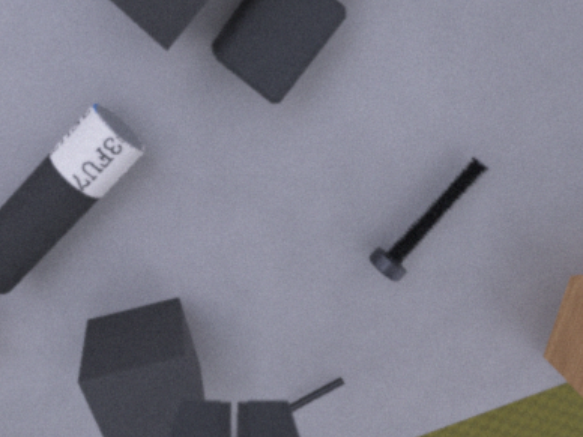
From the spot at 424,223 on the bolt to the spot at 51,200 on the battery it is 133 mm.
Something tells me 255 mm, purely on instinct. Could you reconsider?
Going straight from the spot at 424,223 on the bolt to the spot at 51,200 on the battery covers 133 mm.
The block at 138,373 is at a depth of 182 mm.
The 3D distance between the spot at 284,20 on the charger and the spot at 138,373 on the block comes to 121 mm.
